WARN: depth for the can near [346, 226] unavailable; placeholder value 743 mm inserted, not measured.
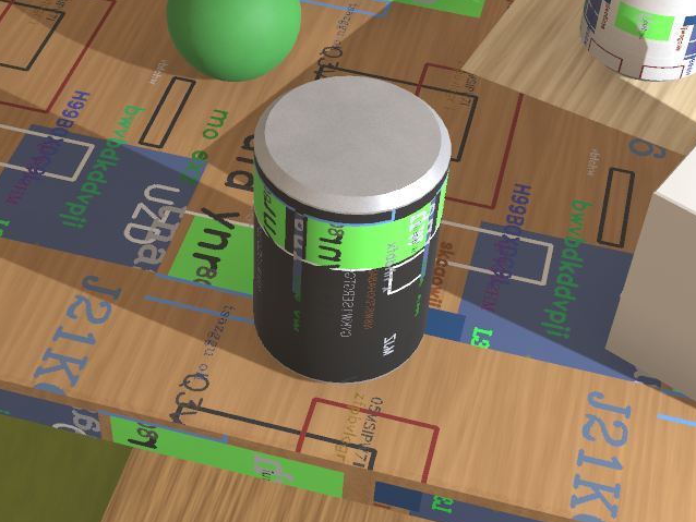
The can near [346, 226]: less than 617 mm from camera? yep
